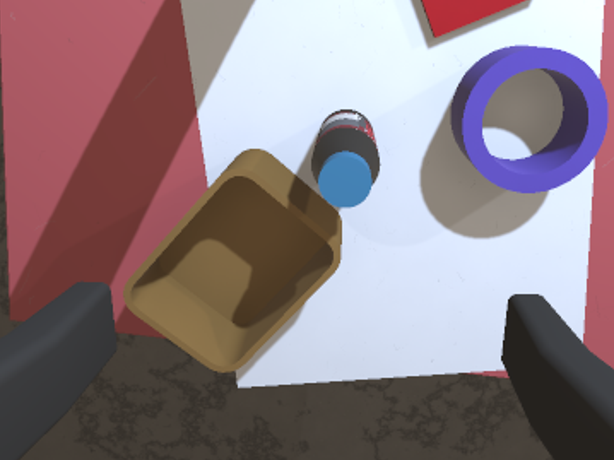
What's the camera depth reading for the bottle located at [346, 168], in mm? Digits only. 300
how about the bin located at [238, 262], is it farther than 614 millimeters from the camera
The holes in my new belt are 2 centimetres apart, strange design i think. No
